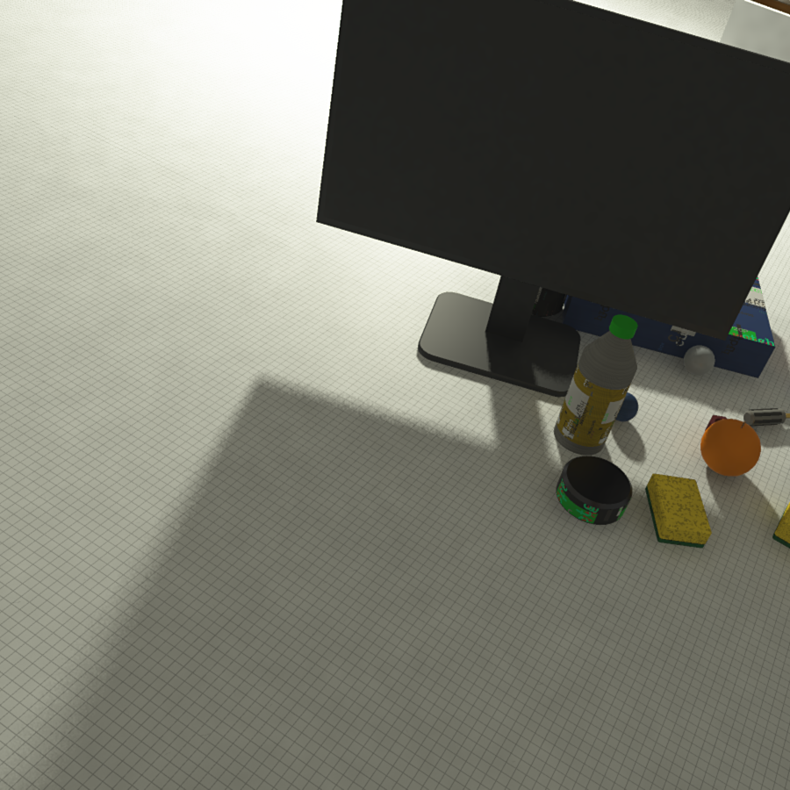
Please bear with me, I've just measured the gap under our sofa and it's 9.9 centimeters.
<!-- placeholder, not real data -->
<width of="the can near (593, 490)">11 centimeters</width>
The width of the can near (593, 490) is 8.1 centimeters.
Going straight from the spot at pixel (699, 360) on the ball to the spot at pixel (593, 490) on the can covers 35.8 centimeters.
